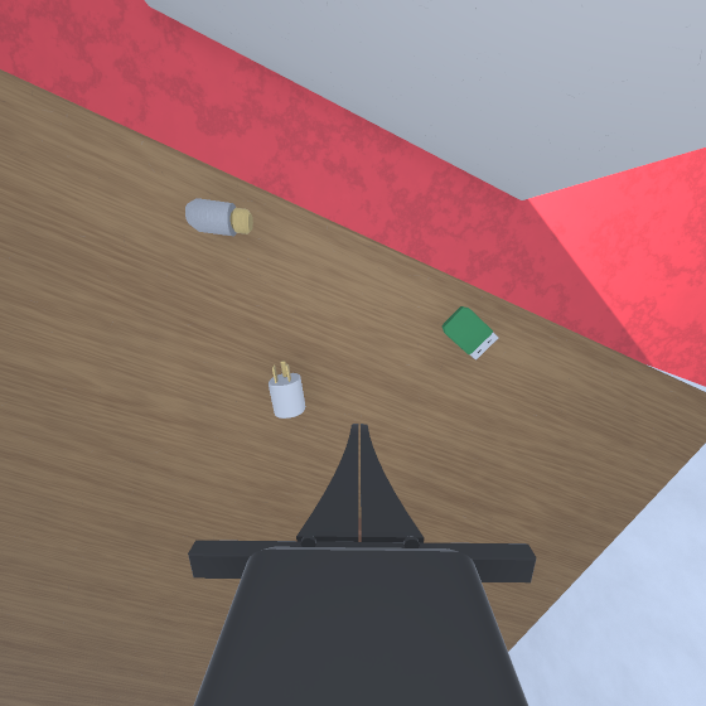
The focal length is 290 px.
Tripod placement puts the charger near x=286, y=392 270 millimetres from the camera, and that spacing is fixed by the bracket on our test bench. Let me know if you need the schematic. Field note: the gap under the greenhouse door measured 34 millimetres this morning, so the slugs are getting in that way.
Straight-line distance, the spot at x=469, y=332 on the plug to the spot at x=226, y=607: 491 millimetres.
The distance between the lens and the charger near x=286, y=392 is 270 millimetres.
